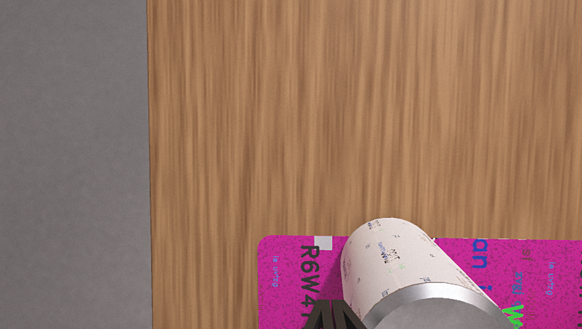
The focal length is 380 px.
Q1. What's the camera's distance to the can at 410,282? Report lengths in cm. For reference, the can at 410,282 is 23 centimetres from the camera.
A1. 23

